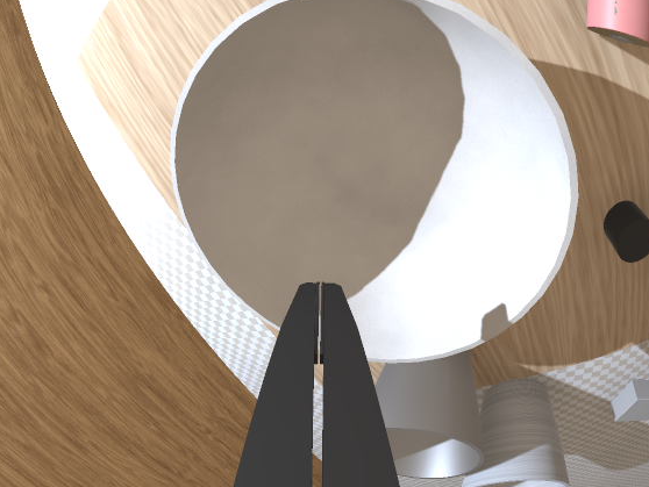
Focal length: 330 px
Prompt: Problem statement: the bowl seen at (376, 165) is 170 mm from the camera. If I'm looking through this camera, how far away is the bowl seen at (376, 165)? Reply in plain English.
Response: 170 mm, as you mentioned.

